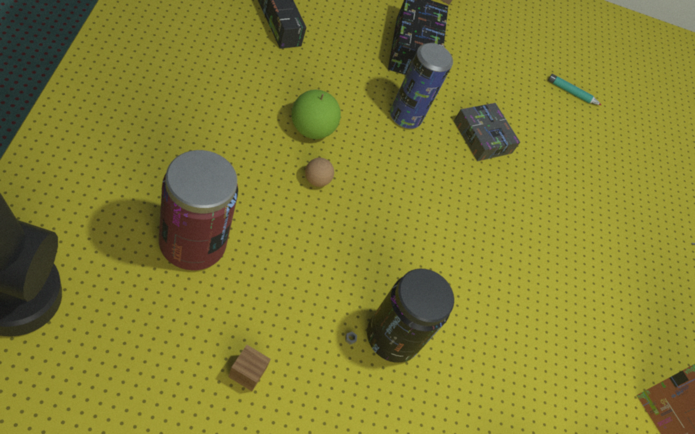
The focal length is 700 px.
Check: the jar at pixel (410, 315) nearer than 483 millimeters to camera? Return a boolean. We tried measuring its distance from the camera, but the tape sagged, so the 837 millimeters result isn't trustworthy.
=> False
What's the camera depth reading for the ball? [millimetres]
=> Approximately 938 millimeters.
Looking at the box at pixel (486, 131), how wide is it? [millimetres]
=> I'd estimate 74 millimeters.
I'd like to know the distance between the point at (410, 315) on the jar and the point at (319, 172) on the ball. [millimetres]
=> It's about 266 millimeters.
